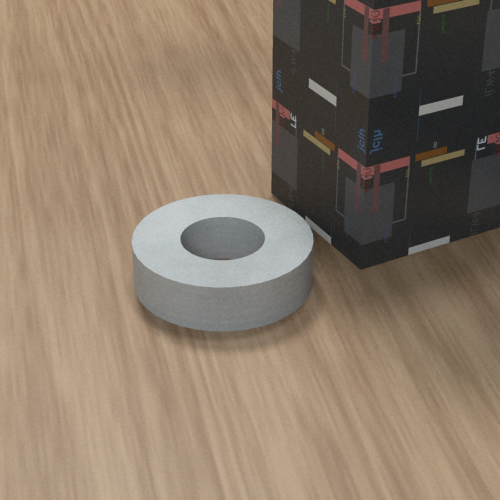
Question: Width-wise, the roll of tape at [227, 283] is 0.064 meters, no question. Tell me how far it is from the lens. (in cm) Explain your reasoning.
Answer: Real span: about 6.4 cm (given)
Edge pixels: (133, 262), (312, 262)
Span in the image = 312 - 133 = 179 px
Focal length: about 1260 px
Distance = focal length * real span / span in the image = 1260 * 6.4 / 179 = 45.1 cm
